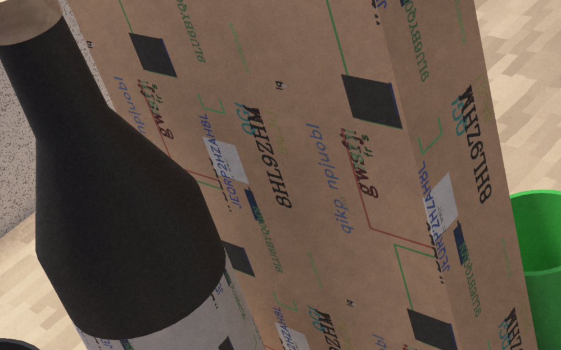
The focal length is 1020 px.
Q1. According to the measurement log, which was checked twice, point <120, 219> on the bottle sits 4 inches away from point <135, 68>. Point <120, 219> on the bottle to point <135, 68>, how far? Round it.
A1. 4 inches

